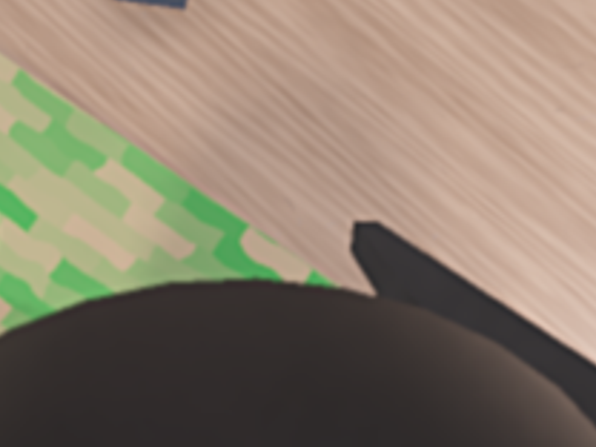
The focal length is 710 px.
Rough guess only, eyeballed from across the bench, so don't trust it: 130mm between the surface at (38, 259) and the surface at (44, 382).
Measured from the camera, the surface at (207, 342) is 48mm away.
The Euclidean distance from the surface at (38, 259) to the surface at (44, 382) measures 247mm.
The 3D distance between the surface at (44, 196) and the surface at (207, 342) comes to 249mm.
